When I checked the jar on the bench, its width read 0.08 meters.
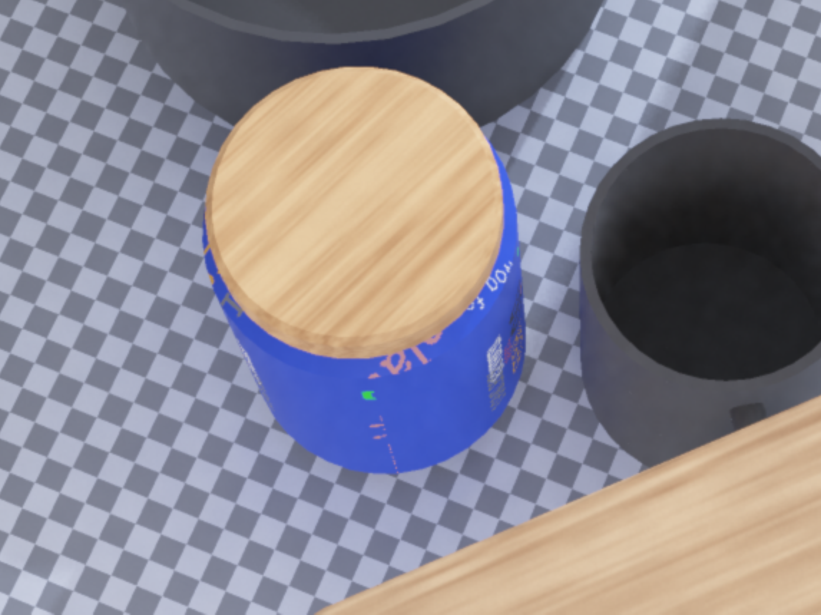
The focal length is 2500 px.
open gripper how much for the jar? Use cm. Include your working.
Real size = 8.0 cm (from the question)
No estimate is needed, so the answer is 8.0 cm.
